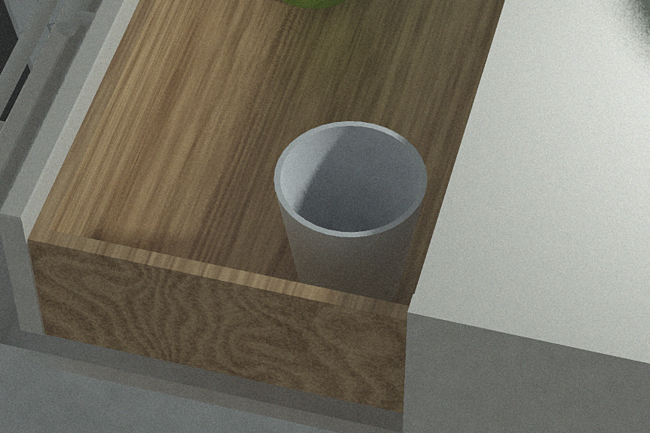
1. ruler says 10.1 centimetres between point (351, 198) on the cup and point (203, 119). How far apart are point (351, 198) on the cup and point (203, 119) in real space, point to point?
10.1 centimetres
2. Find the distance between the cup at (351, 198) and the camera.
88.8 centimetres
